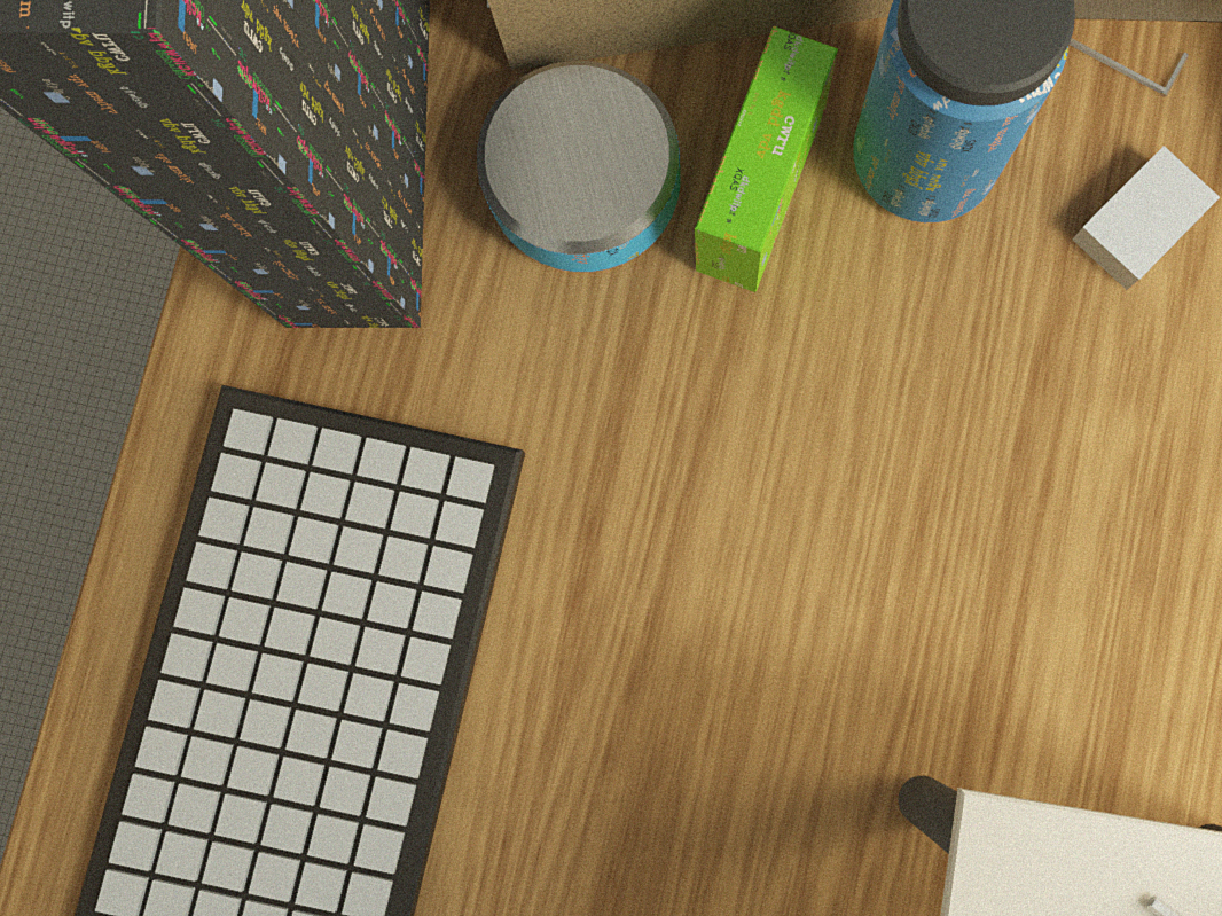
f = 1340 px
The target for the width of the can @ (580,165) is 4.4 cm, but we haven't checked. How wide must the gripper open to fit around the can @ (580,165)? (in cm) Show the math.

Depth ≈ 55.7 cm
Endpoints: (477, 166), (679, 166)
Apparent span = 679 − 477 = 202 px
Physical span = depth × apparent span ÷ focal length = 55.7 × 202 ÷ 1340 = 8.4 cm
